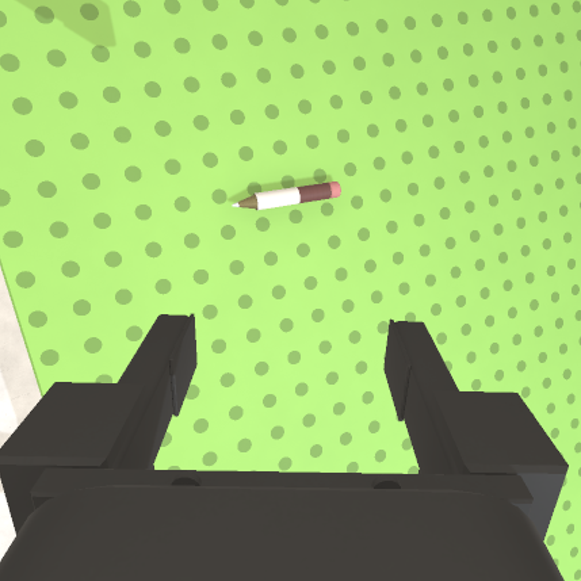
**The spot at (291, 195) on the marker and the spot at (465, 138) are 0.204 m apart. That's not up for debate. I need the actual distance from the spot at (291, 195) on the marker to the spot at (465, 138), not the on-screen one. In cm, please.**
20.4 cm.

